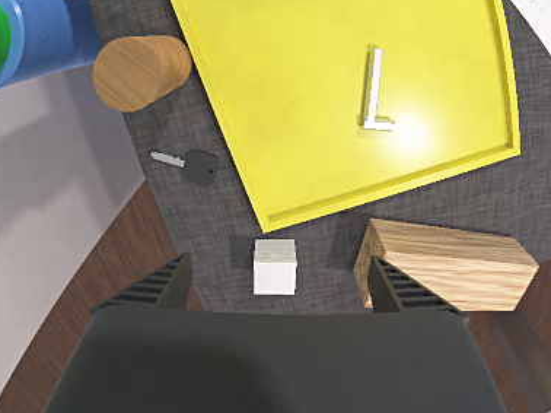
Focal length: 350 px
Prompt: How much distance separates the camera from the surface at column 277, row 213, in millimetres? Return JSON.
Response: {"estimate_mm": 290}

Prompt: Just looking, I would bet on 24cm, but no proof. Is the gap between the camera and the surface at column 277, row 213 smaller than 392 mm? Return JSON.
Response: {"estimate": true}

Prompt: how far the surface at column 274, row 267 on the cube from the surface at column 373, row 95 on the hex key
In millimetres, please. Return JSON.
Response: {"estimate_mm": 152}

